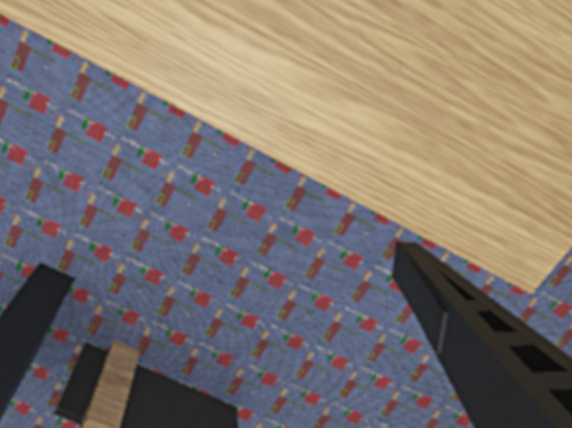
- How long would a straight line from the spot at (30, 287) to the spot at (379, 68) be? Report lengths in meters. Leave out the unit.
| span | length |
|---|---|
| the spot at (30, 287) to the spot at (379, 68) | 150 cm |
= 1.5
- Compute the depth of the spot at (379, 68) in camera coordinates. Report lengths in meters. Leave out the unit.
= 0.529
